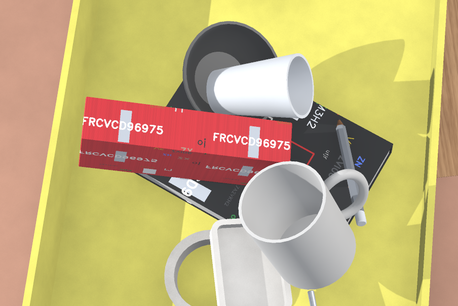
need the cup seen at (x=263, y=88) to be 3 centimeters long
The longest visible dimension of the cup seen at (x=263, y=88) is 11 centimeters.
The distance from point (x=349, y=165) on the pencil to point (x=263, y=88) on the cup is 12 centimeters.
